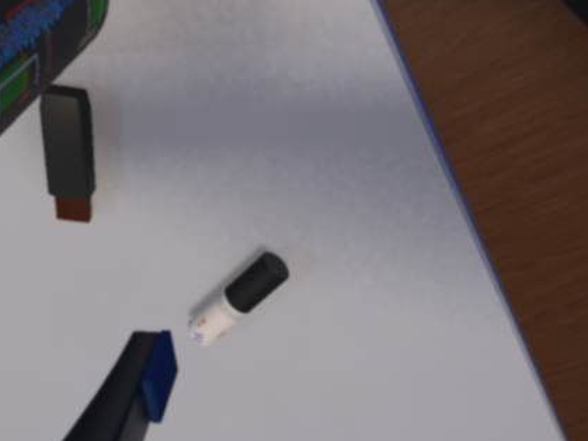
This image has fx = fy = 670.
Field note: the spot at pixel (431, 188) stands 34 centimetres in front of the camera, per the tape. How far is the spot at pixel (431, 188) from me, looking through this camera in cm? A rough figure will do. 34 centimetres
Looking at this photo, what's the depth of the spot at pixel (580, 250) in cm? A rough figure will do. 144 centimetres
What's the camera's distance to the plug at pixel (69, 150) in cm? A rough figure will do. 33 centimetres
